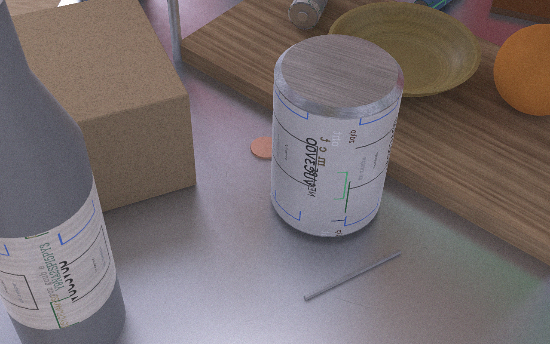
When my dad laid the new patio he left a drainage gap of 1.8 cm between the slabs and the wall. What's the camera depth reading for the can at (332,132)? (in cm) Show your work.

Actual size ~ 7.1 cm
Opposite edges: (272, 134), (393, 137)
Size in the image = sqrt((393 - 272)**2 + (137 - 134)**2) = 121 px
Focal length ~ 700 px
Distance from the camera = focal length * actual size / size in the image = 700 * 7.1 / 121 = 41.1 cm
